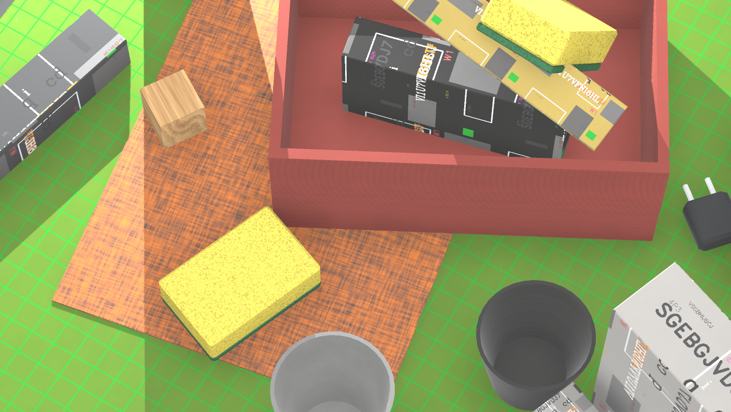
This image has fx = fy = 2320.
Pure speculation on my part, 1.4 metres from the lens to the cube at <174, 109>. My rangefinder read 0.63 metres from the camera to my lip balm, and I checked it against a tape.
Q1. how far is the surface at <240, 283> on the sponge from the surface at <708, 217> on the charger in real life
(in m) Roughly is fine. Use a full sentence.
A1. A string stretched from the surface at <708, 217> on the charger to the surface at <240, 283> on the sponge would measure 0.4 metres.

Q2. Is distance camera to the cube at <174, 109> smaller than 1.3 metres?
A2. no

